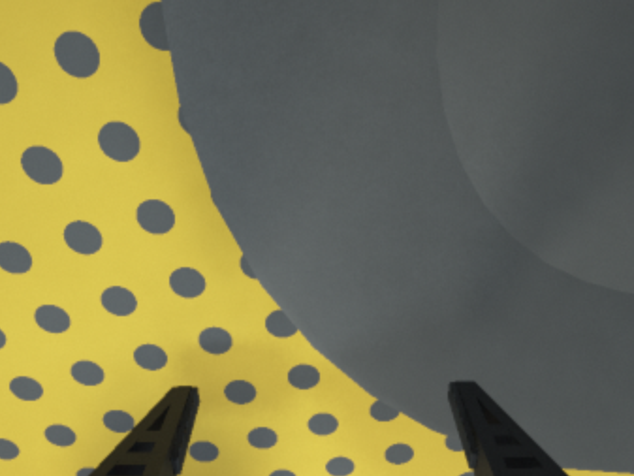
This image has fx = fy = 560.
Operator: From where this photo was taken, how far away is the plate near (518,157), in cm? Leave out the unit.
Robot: 12.9
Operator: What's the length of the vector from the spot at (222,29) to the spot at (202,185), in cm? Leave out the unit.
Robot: 4.1
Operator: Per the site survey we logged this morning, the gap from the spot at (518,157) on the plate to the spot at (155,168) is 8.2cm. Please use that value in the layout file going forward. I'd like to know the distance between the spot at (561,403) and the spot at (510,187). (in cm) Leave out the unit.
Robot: 6.2
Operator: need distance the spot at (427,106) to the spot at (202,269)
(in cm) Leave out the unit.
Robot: 6.7
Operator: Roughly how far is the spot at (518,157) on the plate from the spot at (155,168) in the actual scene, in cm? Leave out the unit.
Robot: 8.2
